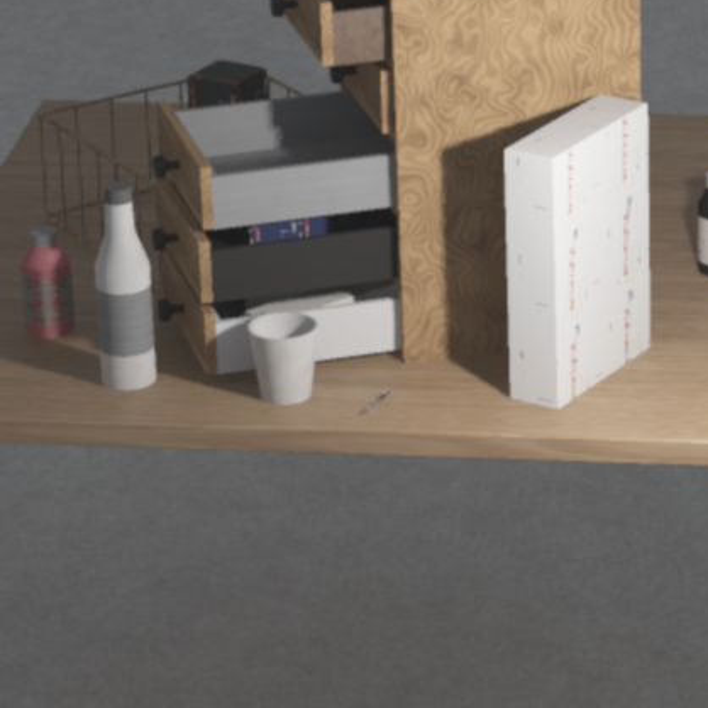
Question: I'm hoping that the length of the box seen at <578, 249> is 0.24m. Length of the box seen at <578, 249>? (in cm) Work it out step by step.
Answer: Distance ≈ 490.3 cm
Edge pixels: (576, 109), (579, 395)
Apparent size = sqrt((579 - 576)^2 + (395 - 109)^2) = 286 px
Focal length ≈ 4470 px
Physical size = distance * apparent size / focal length = 490.3 * 286 / 4470 = 31.4 cm
